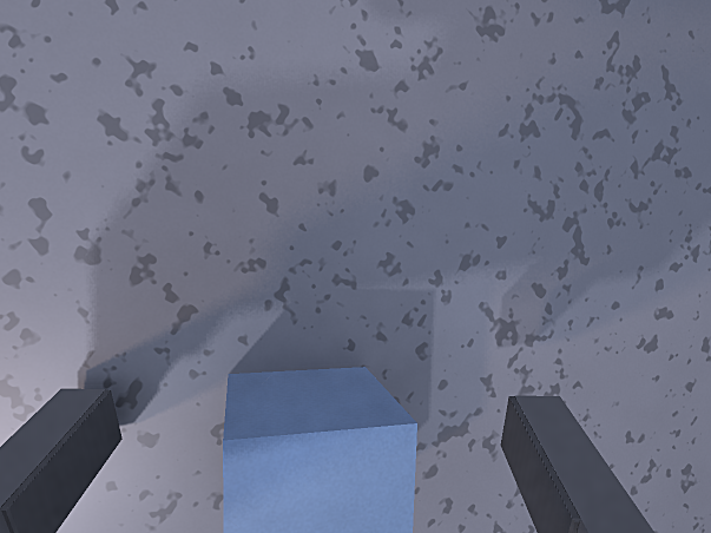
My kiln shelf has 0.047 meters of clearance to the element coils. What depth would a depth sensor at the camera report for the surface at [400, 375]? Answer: 0.12 meters
